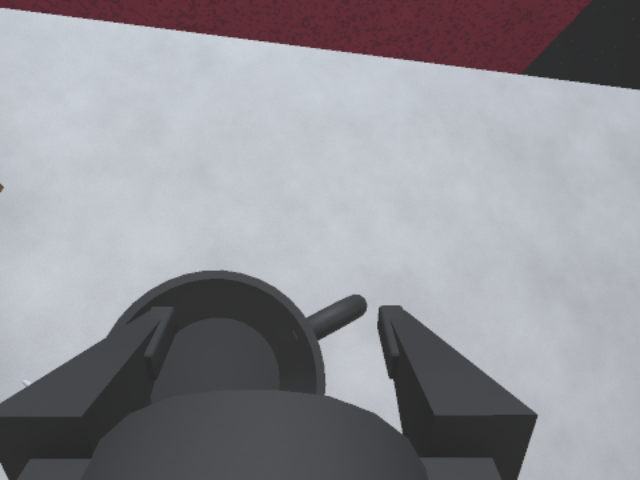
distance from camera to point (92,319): 0.232 m
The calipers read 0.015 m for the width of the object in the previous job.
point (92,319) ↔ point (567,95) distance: 0.375 m
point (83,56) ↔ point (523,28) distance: 0.609 m
